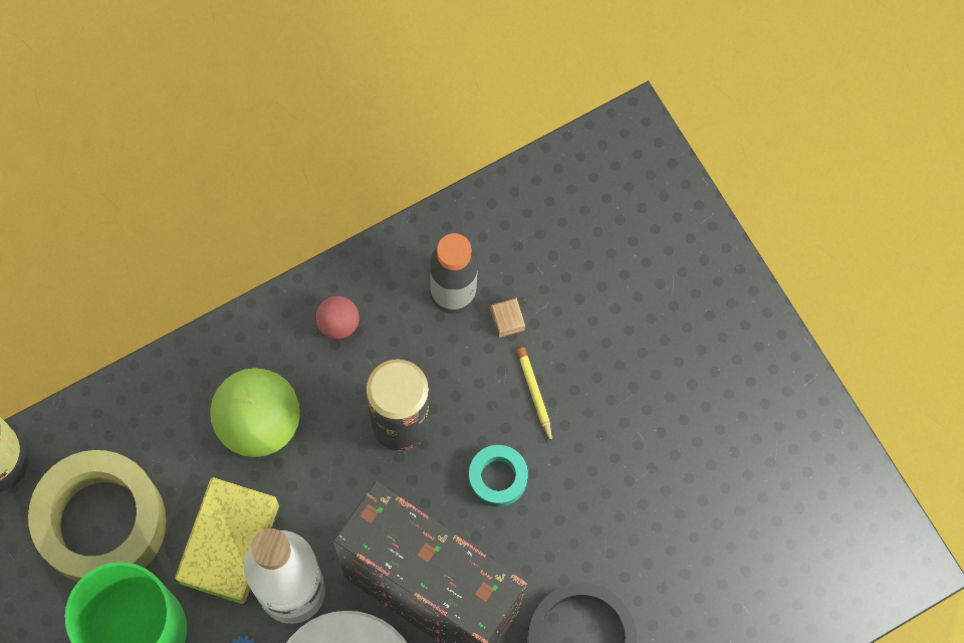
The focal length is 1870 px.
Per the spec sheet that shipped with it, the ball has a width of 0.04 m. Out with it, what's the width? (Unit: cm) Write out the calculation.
Physical size = 4.0 cm (from the question)
There's nothing to calculate: the width is 4.0 cm.
